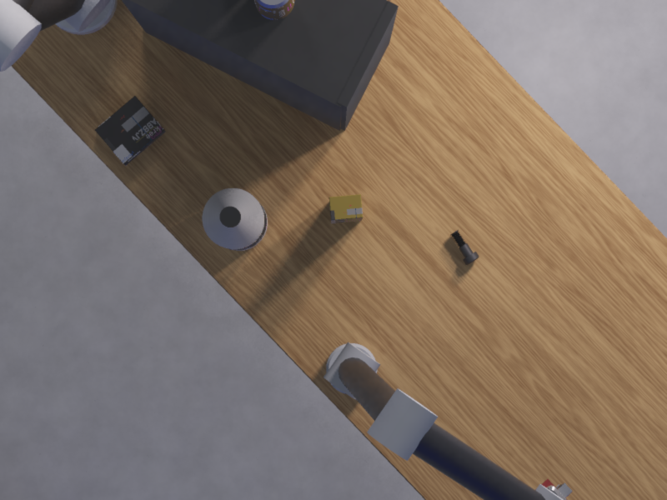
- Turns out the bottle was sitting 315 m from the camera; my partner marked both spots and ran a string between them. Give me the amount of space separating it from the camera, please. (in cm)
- About 315 centimeters, going by the photo. Is 315 m a typo?
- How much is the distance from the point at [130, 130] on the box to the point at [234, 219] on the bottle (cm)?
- 36 centimeters
